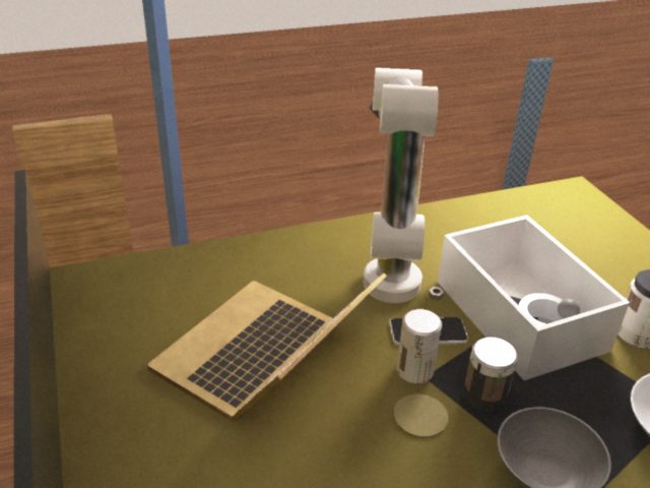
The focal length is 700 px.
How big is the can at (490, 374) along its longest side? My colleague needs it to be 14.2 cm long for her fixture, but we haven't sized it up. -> 12.4 cm or so.
